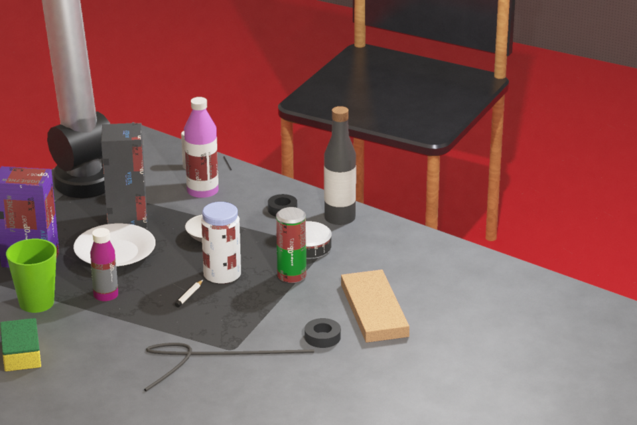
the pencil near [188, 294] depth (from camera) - 3.09 m
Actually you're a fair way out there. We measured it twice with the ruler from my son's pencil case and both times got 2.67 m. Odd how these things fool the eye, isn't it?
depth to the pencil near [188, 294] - 2.67 m
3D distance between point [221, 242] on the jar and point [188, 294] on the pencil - 0.1 m
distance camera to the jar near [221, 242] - 2.66 m
